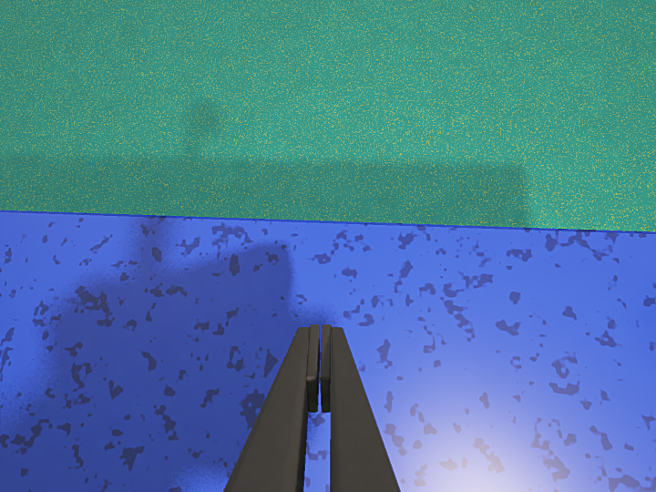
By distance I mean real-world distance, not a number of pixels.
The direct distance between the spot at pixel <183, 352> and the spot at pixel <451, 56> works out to 120 centimetres.
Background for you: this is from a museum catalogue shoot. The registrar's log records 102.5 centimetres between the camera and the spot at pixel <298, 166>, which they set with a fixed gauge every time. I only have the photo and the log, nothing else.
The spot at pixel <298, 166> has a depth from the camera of 102.5 centimetres.
